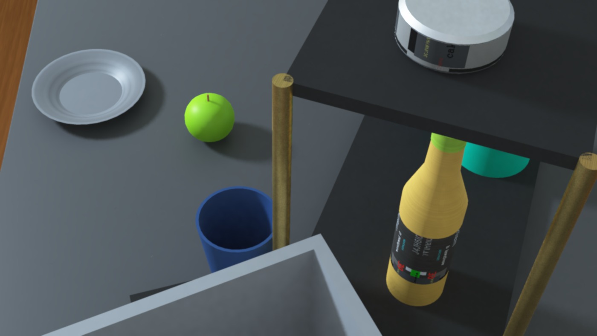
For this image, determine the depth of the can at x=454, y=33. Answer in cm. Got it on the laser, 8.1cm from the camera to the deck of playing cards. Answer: 55.2
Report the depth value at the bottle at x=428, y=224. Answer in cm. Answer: 70
